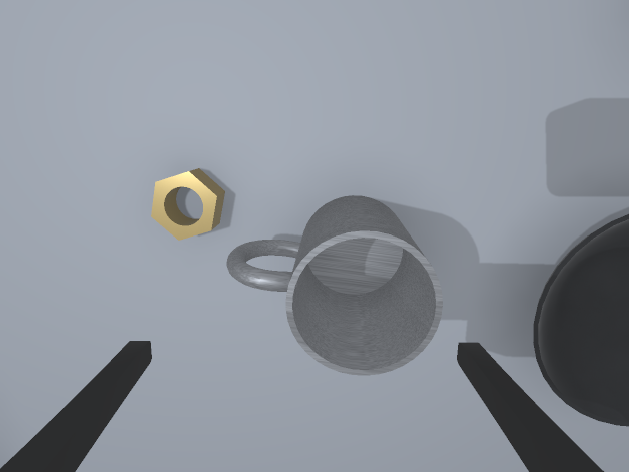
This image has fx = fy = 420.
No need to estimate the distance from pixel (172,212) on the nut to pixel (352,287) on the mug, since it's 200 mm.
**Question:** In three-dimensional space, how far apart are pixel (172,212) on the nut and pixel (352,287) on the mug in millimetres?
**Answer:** 200

